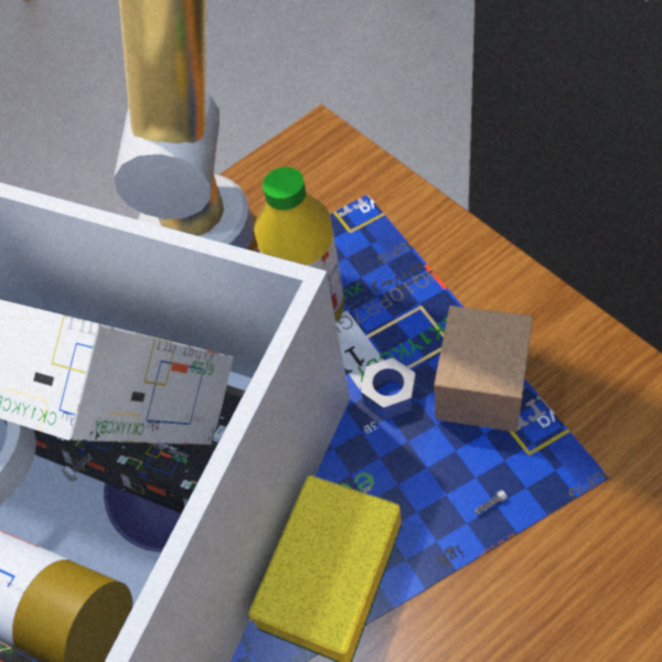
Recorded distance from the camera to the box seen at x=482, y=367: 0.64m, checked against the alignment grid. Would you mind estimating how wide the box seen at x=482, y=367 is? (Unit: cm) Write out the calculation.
Depth ≈ 64.0 cm (from the question)
Opposite edges: (440, 362), (524, 373)
Apparent size = √((524 - 440)² + (373 - 362)²) = 85 px
Focal length ≈ 890 px
True size = depth · apparent size / focal length = 64.0 · 85 / 890 = 6.1 cm
